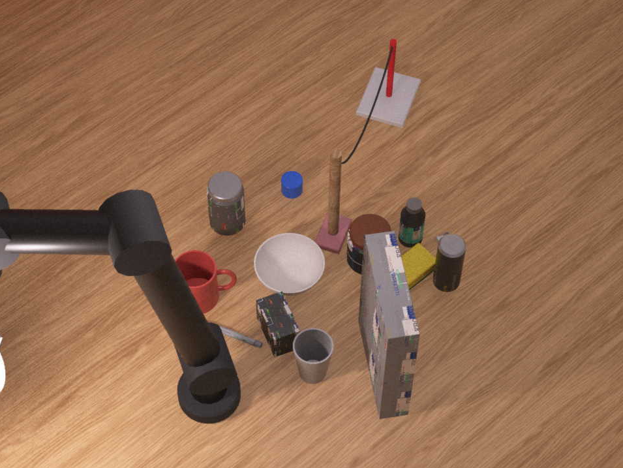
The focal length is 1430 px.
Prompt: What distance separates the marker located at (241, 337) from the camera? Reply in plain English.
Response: The marker located at (241, 337) has a depth from the camera of 2.69 metres.

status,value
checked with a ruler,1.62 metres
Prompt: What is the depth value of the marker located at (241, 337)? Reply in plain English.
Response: The camera sees the marker located at (241, 337) at a depth of 1.62 metres.

